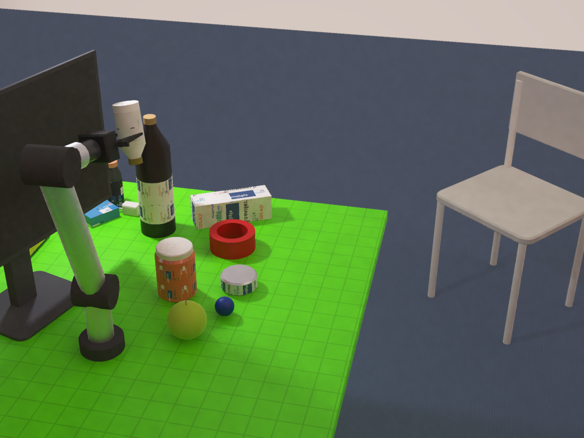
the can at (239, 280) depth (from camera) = 1.9 m
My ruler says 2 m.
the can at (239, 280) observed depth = 2 m
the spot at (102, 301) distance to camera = 1.7 m
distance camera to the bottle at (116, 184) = 2.3 m
